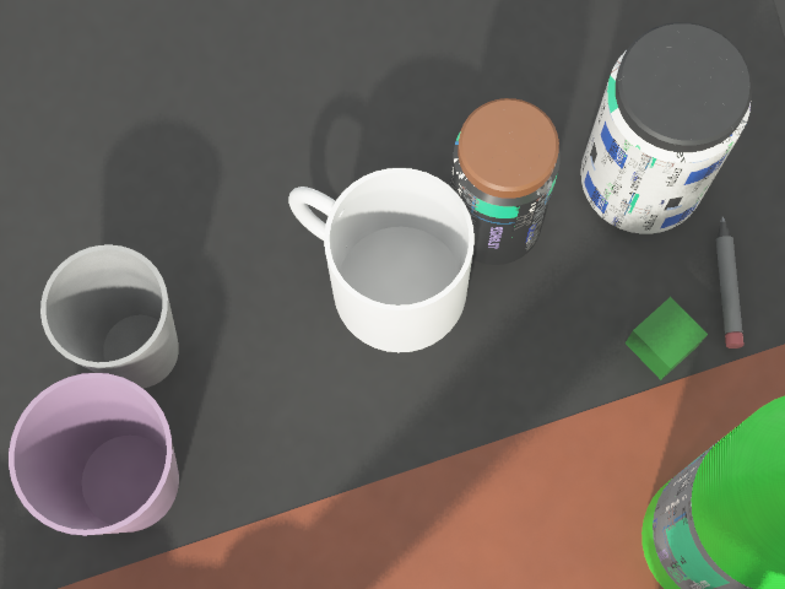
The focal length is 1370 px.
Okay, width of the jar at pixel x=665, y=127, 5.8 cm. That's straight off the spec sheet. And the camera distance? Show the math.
True size ≈ 5.8 cm (from the question)
Endpoints: (600, 106), (730, 149)
Size in pixels = √((730 − 600)² + (149 − 106)²) = 137 px
Depth = focal length × true size / size in pixels = 1370 × 5.8 / 137 = 58.0 cm
